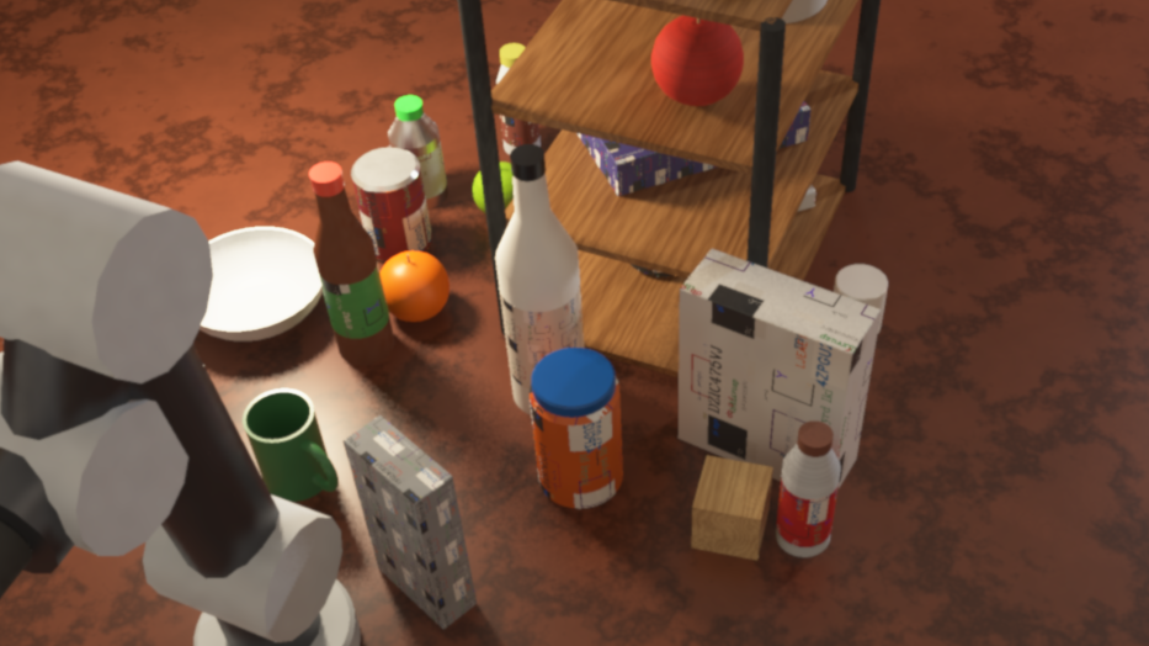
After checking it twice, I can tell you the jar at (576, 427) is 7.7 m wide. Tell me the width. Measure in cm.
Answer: I think there's been a mix-up: it looks like 7.7 centimeters, not 7.7 m.
